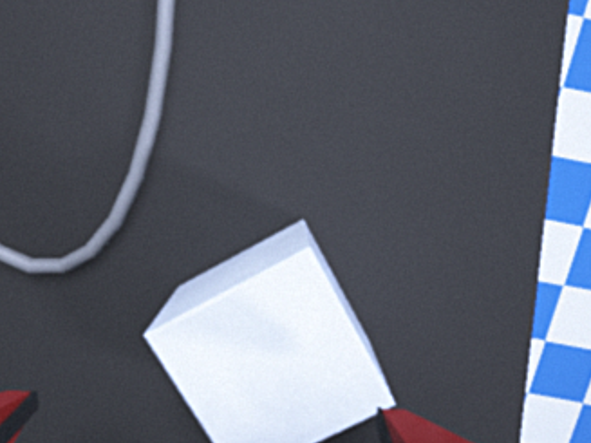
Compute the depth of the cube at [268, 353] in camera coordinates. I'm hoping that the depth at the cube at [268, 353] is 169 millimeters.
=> roughly 134 millimeters
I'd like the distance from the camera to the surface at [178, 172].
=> roughly 175 millimeters
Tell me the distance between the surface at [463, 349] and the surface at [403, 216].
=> roughly 53 millimeters
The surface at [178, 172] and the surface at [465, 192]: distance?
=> roughly 95 millimeters
